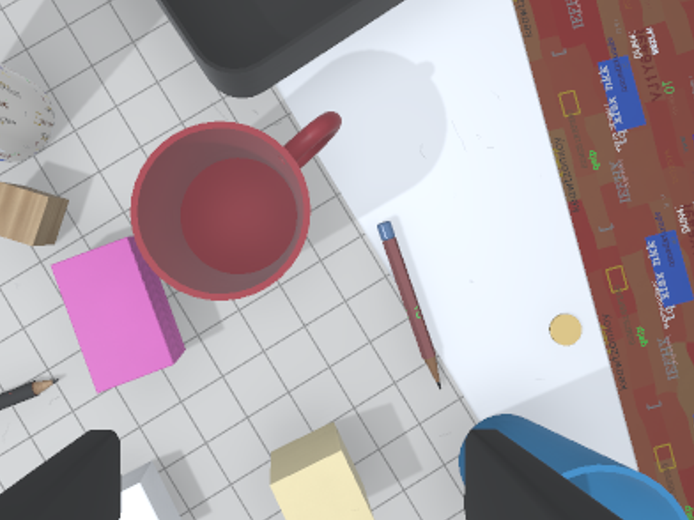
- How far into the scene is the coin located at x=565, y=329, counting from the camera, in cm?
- roughly 35.3 cm
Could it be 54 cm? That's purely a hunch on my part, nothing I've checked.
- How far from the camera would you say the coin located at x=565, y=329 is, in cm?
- roughly 35.3 cm
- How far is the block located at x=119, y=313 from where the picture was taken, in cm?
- roughly 28.3 cm
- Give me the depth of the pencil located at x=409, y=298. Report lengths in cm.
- roughly 33.1 cm
